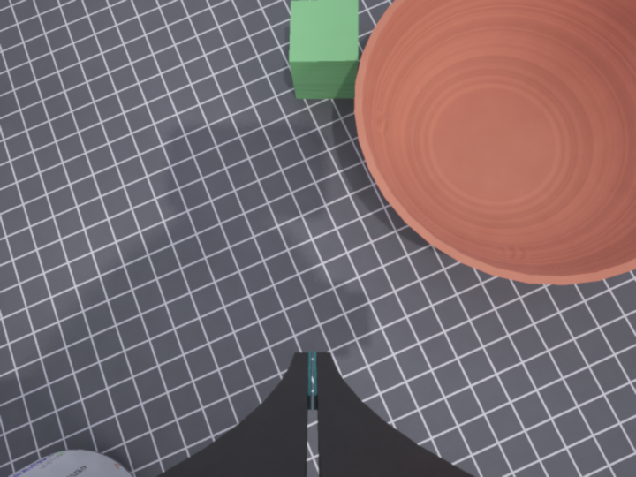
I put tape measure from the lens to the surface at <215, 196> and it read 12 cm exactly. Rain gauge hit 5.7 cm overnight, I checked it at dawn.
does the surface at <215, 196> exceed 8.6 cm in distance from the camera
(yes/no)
Yes
